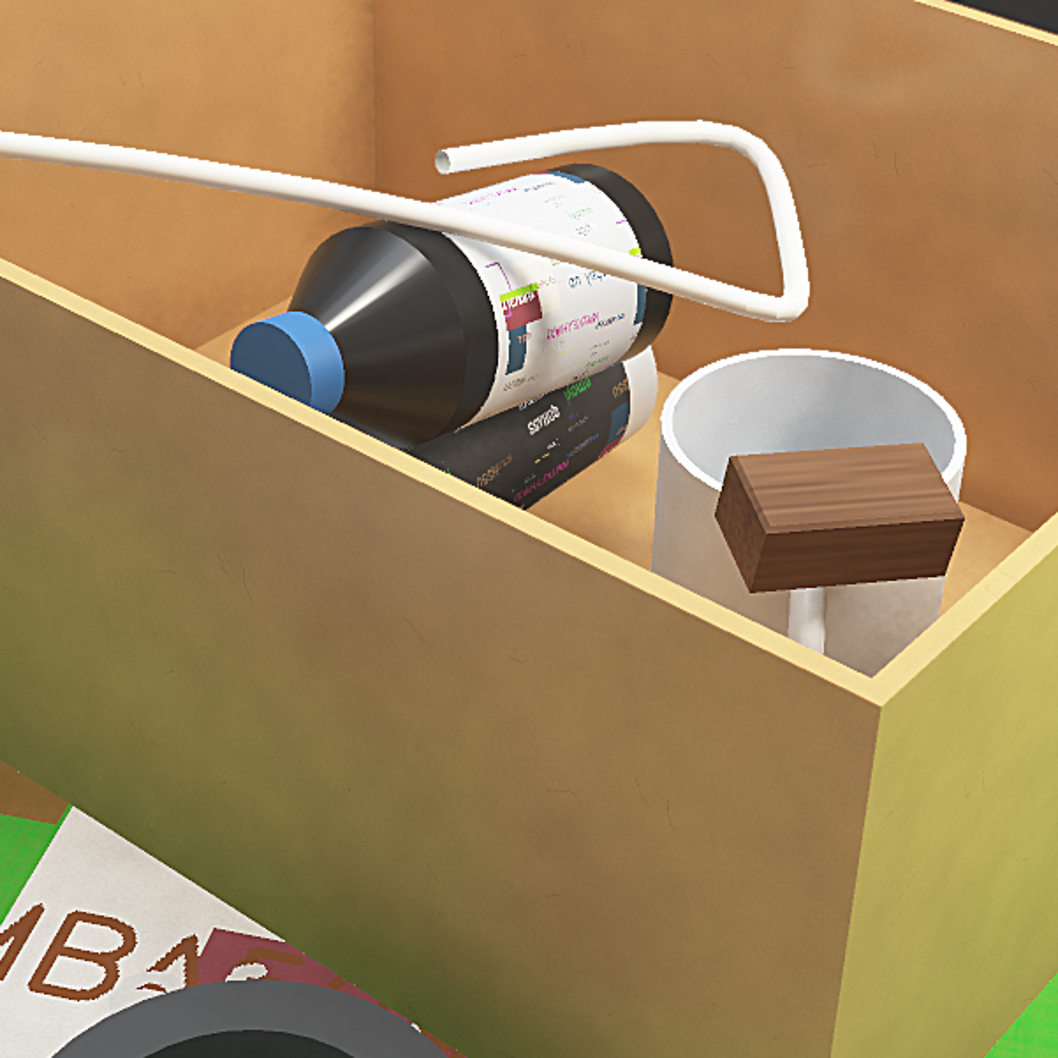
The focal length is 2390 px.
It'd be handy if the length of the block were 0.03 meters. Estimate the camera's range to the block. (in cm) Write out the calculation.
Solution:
Real size ≈ 6.2 cm
Edges: (719, 526), (958, 506)
Apparent size = √((958 - 719)² + (526 - 506)²) = 240 px
Depth = focal length · real size / apparent size = 2390 · 6.2 / 240 = 61.7 cm
